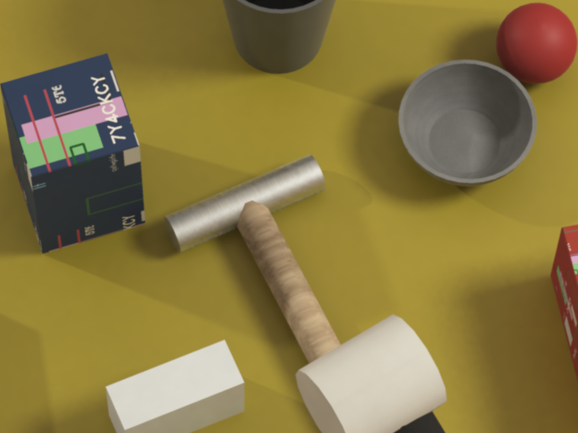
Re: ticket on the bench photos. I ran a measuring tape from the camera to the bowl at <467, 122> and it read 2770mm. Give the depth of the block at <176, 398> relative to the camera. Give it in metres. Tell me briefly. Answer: That's 2.58 m.
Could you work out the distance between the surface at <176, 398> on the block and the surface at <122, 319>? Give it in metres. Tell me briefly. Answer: I get 0.14 m.
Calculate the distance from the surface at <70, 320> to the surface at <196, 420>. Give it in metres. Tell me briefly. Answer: 0.16 m
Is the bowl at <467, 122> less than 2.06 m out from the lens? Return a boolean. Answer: False
